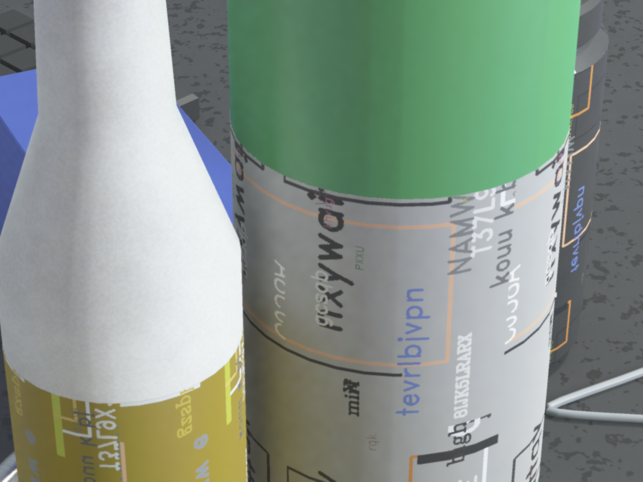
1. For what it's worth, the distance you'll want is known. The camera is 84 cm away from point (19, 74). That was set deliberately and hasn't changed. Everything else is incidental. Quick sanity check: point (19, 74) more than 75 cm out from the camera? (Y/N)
Y
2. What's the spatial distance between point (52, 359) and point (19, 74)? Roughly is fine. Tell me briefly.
Measured point to point, point (52, 359) and point (19, 74) are 32 cm apart.
